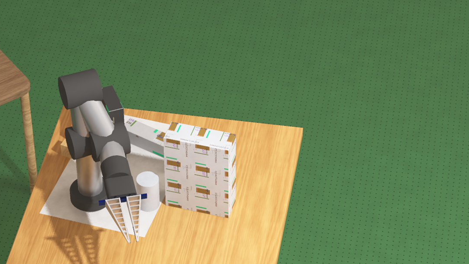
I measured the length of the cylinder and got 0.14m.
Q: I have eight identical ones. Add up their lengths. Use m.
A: 1.12m
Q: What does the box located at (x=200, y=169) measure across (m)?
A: 0.24m
